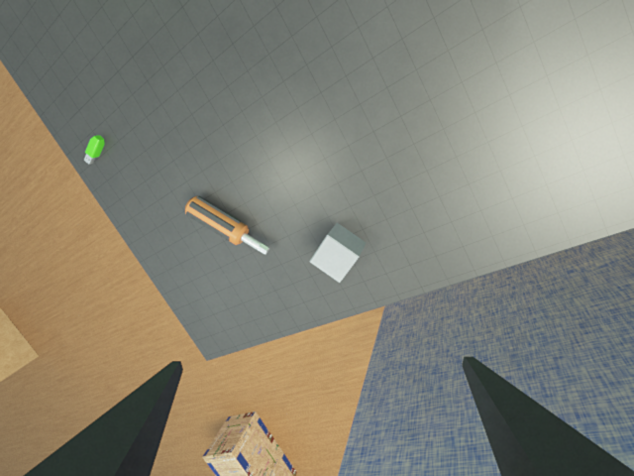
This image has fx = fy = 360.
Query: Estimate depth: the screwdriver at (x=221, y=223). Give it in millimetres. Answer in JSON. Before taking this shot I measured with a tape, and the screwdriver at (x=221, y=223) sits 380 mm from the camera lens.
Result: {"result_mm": 380}
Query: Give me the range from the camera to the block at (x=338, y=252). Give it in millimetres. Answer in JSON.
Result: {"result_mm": 336}
